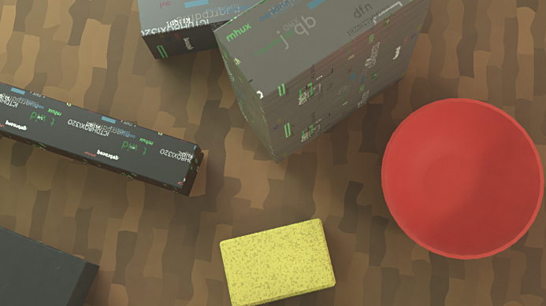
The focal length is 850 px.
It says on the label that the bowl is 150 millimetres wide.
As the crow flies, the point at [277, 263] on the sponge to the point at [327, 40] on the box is 269 millimetres.
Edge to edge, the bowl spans 150 millimetres.
